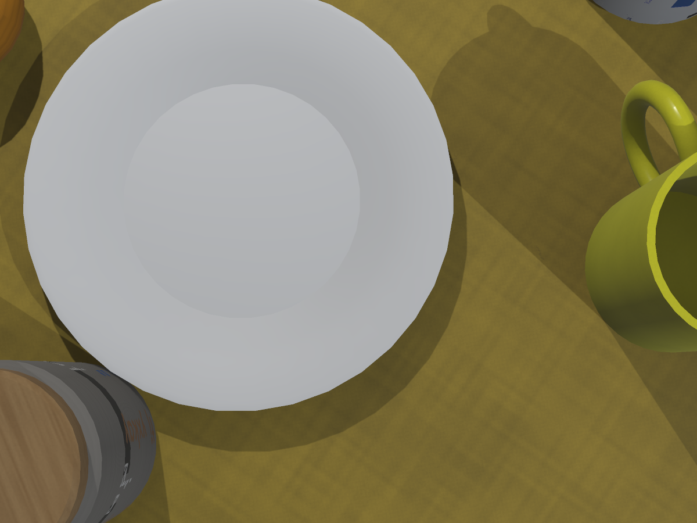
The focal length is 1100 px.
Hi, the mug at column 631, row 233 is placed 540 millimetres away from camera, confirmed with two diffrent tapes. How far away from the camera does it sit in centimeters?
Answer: 54
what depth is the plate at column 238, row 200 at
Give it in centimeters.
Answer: 64.2
